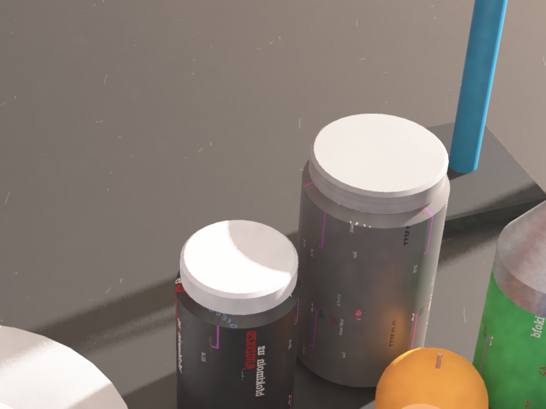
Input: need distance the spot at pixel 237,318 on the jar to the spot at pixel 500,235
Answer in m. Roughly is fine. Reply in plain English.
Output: About 0.15 m.
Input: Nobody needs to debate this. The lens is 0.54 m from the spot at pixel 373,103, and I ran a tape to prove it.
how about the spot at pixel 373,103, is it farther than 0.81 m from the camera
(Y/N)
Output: N
